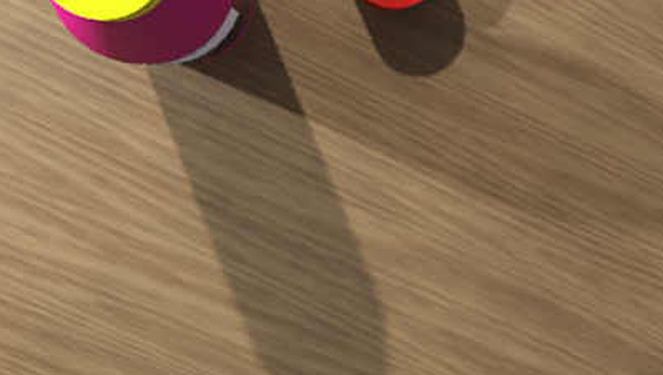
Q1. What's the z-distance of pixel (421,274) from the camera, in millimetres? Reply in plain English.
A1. Pixel (421,274) is at a depth of 387 mm.

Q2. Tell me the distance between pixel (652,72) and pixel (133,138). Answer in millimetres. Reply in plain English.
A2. The distance from pixel (652,72) to pixel (133,138) is 216 mm.

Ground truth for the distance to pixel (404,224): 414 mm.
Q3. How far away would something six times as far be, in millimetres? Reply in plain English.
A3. Going by the figure you gave, it's 2484 mm.

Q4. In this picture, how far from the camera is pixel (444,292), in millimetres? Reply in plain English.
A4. The distance between the lens and pixel (444,292) is 419 mm.

